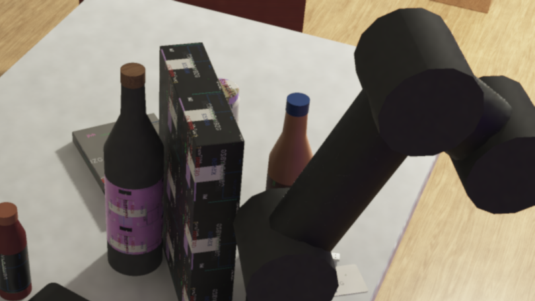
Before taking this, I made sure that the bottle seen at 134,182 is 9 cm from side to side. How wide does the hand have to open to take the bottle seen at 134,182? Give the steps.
Physical size ≈ 9.0 cm (from the question)
Answer: 9.0 cm
